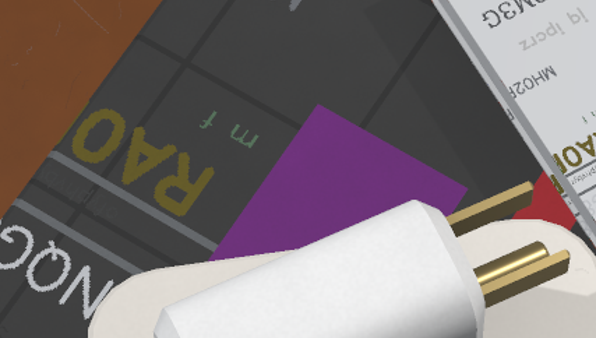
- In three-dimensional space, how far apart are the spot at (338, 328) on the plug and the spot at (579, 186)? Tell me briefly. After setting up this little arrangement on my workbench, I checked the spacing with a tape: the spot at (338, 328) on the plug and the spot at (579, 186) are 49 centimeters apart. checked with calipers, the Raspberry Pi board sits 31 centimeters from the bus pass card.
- Using the given value, 49 centimeters.
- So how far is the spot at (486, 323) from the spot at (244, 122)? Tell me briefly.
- 48 centimeters
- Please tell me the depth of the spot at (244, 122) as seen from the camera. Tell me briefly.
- Depth: 109 centimeters.
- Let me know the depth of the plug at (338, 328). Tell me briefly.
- The camera is 57.3 centimeters from the plug at (338, 328).
